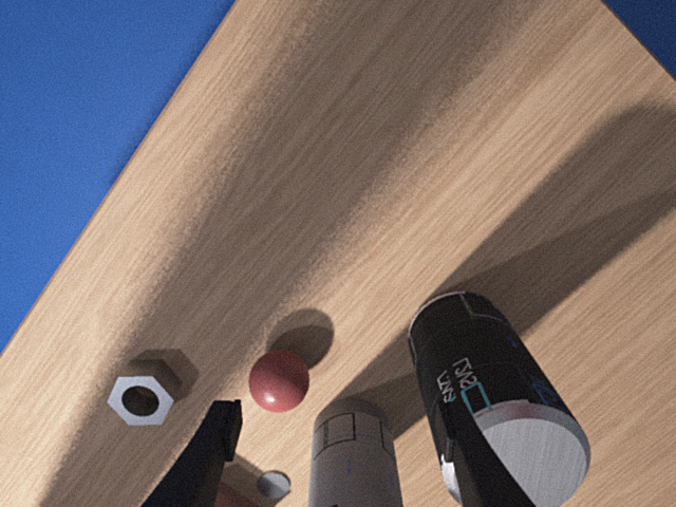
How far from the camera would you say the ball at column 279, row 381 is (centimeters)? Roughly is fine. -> 30 centimetres
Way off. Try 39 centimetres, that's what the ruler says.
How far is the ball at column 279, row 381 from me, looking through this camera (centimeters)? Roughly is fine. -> 39 centimetres
